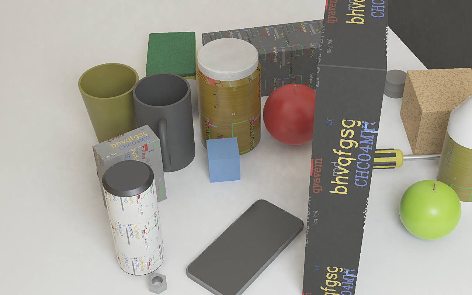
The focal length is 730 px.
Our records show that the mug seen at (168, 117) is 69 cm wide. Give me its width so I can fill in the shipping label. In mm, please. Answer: It looks closer to 69 mm, so I'd double-check that 69 cm.
